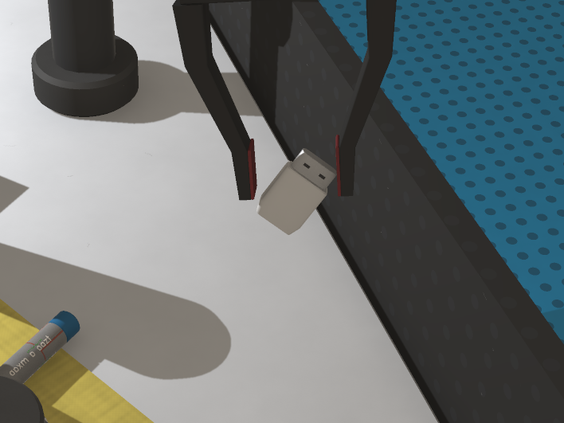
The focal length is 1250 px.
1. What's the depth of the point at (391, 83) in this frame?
2.594 m
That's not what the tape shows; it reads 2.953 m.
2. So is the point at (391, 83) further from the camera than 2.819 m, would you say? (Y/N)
Y
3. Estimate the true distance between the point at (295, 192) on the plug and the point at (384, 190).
0.307 m
